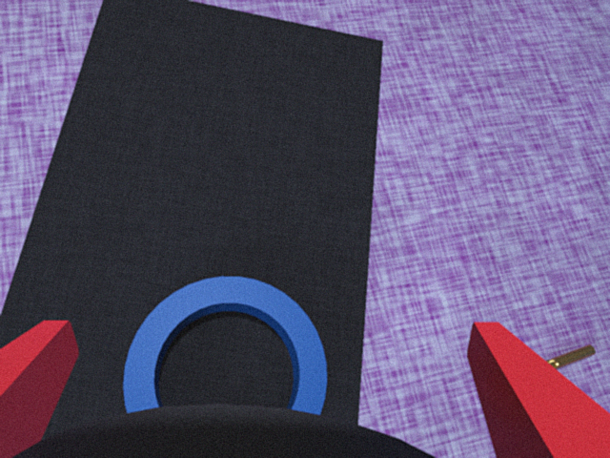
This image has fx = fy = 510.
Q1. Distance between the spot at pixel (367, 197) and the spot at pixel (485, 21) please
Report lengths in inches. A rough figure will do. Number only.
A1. 8

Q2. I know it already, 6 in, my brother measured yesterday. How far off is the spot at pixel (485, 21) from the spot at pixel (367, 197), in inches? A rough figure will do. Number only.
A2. 6

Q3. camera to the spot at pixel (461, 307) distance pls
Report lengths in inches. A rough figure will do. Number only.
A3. 10

